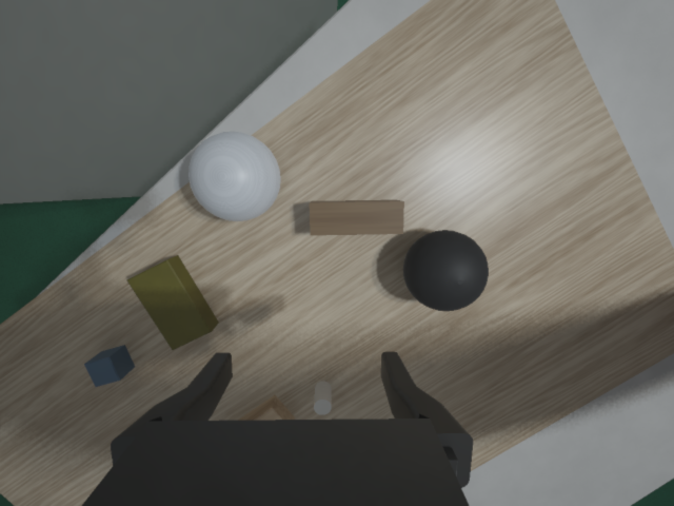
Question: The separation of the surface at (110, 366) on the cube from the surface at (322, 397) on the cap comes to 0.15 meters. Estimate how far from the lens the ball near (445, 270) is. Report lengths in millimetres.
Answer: 184 mm

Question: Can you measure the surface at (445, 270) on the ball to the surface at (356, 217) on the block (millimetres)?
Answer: 62 mm

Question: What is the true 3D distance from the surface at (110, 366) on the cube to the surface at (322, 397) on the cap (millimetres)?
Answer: 150 mm

